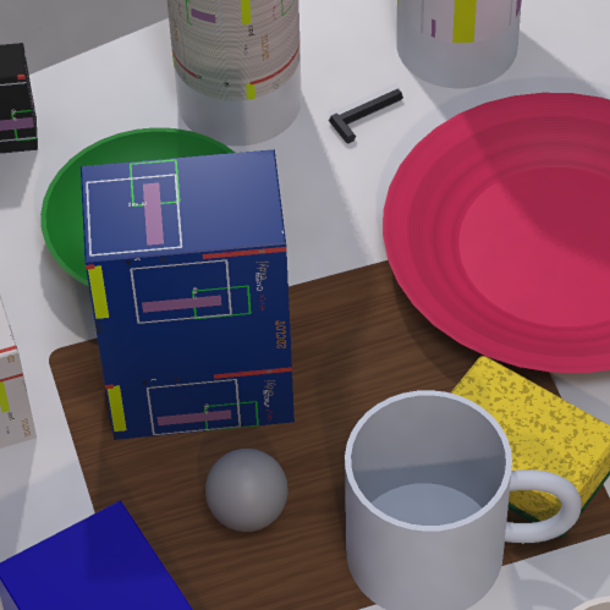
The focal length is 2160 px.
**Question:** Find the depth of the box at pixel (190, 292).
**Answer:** About 1.072 meters.

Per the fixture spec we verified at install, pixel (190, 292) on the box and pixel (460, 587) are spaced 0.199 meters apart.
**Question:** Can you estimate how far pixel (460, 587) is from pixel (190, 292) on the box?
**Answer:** 0.199 meters.

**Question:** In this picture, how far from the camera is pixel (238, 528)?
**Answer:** About 1.111 meters.

